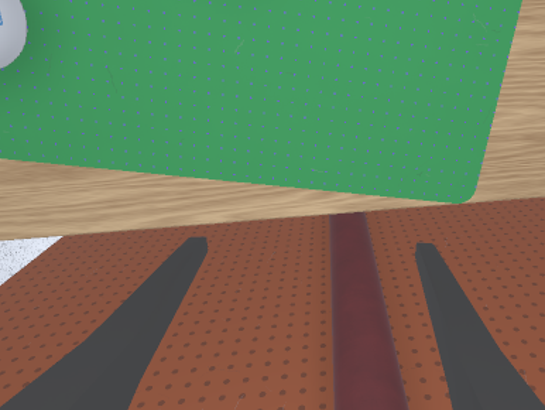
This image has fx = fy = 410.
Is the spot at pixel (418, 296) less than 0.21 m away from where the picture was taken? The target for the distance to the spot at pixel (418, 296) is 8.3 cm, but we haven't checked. nope
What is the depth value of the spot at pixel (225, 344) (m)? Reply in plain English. The distance from the camera to the spot at pixel (225, 344) is 0.679 m.
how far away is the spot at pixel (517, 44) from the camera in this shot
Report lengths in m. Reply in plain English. The depth of the spot at pixel (517, 44) is 0.274 m.
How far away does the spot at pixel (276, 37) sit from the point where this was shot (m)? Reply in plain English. The range from the camera to the spot at pixel (276, 37) is 0.295 m.
